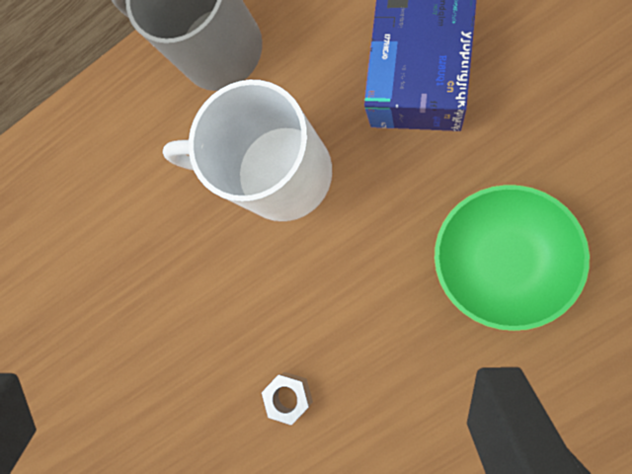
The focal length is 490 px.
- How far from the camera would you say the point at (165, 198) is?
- 42.5 cm.
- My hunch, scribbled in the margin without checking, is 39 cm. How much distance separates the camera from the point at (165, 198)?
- 42.5 cm.
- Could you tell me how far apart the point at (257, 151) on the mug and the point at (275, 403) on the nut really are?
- 20.3 cm.
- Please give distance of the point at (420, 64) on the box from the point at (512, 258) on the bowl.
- 15.4 cm.
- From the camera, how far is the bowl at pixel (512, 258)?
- 35.6 cm.
